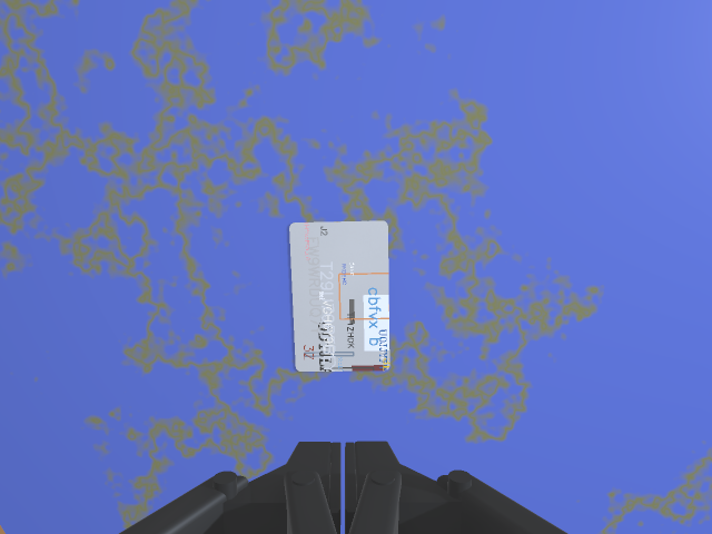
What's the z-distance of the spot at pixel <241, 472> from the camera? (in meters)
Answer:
About 0.335 m
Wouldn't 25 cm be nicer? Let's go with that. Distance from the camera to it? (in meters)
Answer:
About 0.335 m
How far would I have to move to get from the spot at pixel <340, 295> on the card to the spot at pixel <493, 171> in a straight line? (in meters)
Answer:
About 0.106 m
